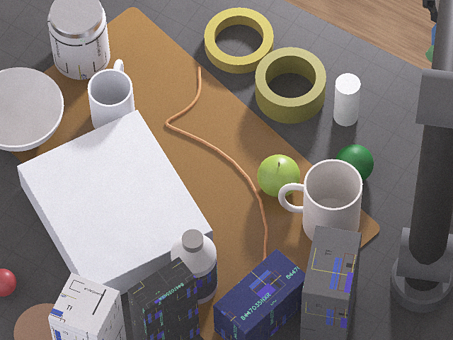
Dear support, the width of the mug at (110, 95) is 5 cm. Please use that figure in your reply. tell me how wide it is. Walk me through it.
True span = 5.0 cm (your figure)
No estimate is needed, so the answer is 5.0 cm.
